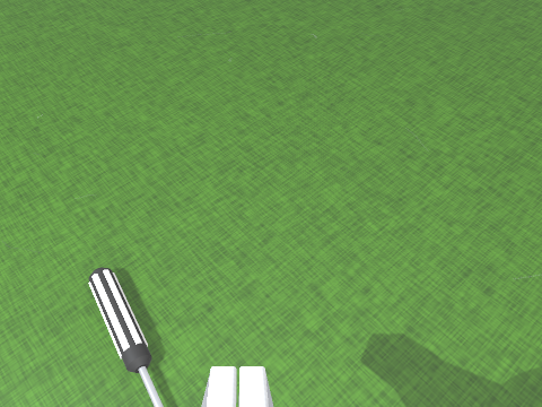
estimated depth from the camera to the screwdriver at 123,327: 24.2 cm
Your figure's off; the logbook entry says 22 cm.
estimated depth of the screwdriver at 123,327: 22 cm
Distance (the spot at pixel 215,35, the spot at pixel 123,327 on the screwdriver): 25.1 cm
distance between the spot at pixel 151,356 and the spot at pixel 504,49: 32.8 cm
